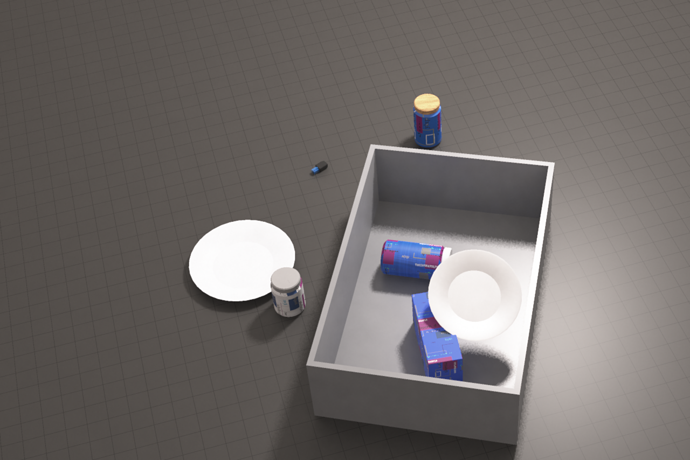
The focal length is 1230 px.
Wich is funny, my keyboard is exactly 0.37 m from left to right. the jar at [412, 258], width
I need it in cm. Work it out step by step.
Distance from the camera ≈ 260.4 cm
Opposite edges: (414, 277), (417, 243)
Size in pixels = √((417 - 414)² + (277 - 243)²) = 34 px
Actual size = distance from the camera × size in pixels / focal length = 260.4 × 34 / 1230 = 7.2 cm
